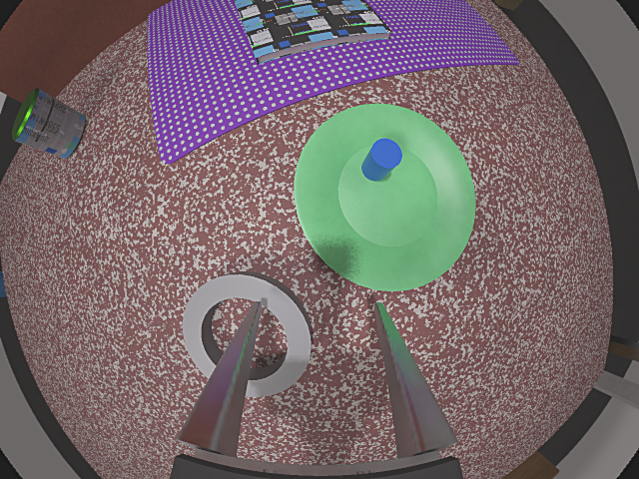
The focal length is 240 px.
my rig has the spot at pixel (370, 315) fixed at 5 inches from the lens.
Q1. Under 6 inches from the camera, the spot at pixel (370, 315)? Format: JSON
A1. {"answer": true}

